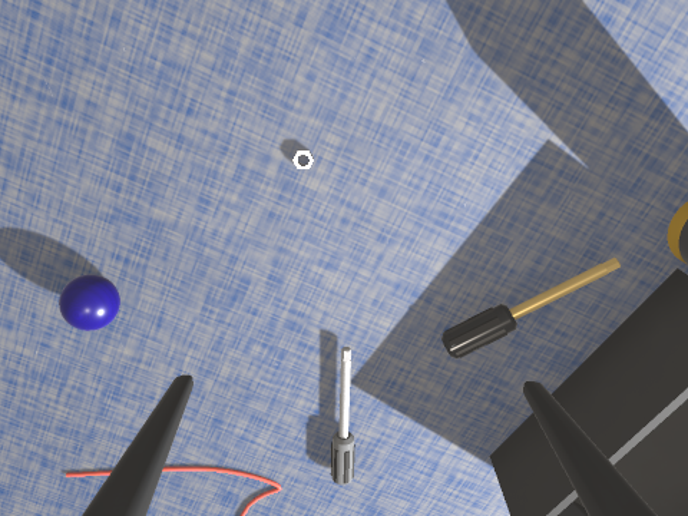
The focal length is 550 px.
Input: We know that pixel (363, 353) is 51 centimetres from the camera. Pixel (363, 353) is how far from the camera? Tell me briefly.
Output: 51 centimetres.
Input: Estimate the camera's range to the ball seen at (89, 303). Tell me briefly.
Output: 44.2 centimetres.
